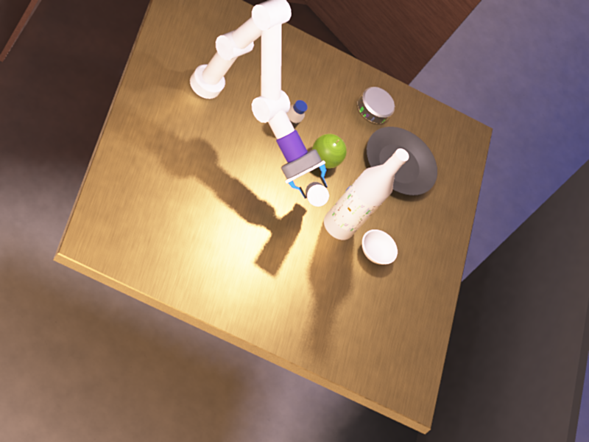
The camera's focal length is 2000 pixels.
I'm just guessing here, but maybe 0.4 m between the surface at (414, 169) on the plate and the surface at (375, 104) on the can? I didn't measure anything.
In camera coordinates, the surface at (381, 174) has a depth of 4.3 m.
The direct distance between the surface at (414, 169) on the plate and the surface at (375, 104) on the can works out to 0.18 m.
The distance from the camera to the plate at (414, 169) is 4.67 m.
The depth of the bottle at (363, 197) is 4.34 m.
